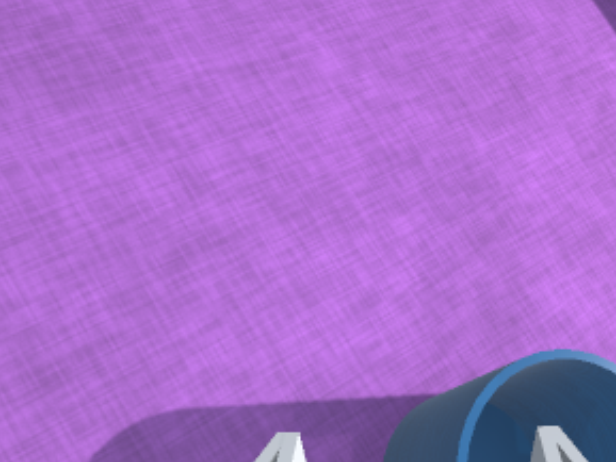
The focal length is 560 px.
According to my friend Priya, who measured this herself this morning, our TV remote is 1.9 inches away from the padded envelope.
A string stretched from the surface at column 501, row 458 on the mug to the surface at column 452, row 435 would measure 4 inches.
